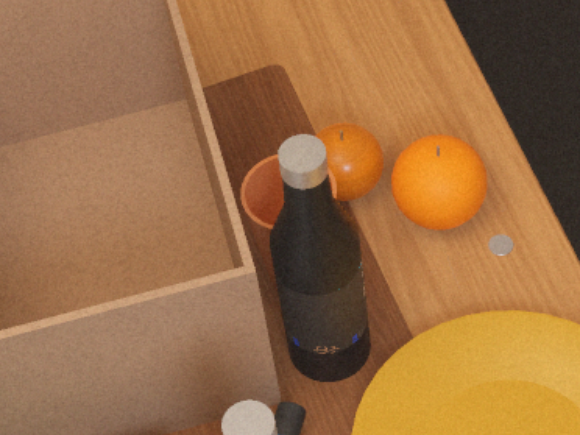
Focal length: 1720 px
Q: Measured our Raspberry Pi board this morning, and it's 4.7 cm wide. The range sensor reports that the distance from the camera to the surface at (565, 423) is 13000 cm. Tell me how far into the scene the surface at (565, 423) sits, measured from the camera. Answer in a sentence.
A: Roughly 119.6 cm. The 13000 cm figure must have the wrong number or unit.
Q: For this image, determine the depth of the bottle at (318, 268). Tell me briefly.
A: It's roughly 112.1 cm from the lens.
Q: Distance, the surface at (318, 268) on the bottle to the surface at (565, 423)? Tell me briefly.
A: 21.7 cm
